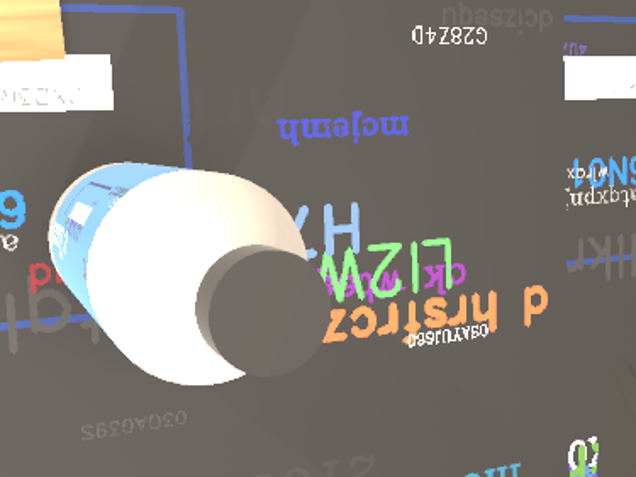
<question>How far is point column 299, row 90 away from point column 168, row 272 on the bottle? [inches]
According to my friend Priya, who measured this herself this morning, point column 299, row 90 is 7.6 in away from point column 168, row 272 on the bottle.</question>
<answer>7.6 in.</answer>
